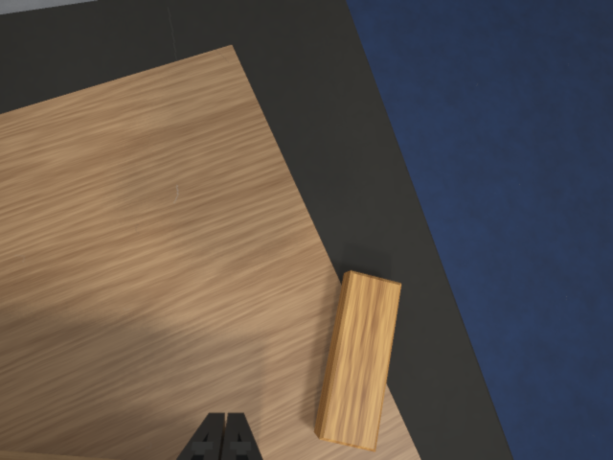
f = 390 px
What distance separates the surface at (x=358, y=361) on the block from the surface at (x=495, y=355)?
1.005 meters
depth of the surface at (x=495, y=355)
1.029 meters
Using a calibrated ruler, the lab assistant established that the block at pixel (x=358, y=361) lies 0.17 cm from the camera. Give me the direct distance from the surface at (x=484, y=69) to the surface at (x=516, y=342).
0.78 meters
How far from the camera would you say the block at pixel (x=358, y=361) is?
I think there's been a mix-up: it looks like 0.166 meters, not 0.17 cm.
